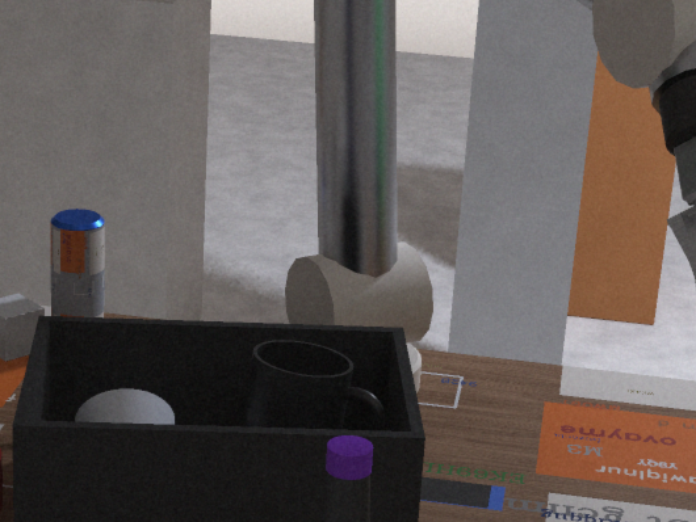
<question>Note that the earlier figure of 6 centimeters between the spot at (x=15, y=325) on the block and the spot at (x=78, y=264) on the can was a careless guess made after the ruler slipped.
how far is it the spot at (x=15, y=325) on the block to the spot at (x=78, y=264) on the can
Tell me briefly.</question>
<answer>About 9 centimeters.</answer>
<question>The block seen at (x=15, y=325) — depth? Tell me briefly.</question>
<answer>It's 184 centimeters away.</answer>
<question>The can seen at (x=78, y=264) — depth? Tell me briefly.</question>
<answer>The can seen at (x=78, y=264) sits about 185 centimeters away.</answer>
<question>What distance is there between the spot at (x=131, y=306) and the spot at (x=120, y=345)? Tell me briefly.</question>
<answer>Around 208 centimeters.</answer>
